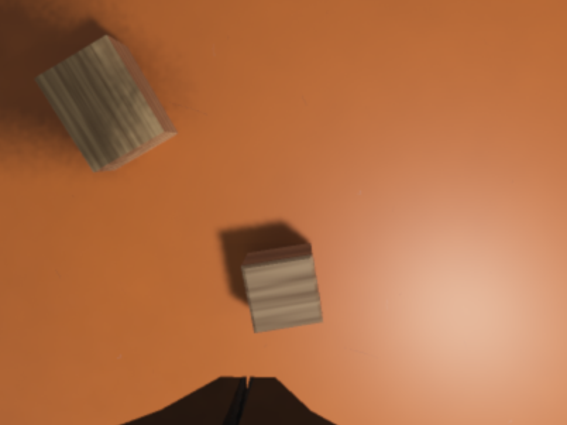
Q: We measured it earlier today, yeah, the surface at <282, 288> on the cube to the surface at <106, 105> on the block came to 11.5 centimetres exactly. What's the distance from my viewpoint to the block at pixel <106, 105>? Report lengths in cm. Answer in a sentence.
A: The distance between the lens and the block at pixel <106, 105> is 24.7cm.
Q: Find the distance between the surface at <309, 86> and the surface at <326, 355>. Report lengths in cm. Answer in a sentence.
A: From the surface at <309, 86> to the surface at <326, 355> it is 14.3cm.
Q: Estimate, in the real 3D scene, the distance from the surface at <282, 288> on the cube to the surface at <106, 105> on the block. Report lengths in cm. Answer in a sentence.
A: The vector from the surface at <282, 288> on the cube to the surface at <106, 105> on the block has a length of 11.5cm.
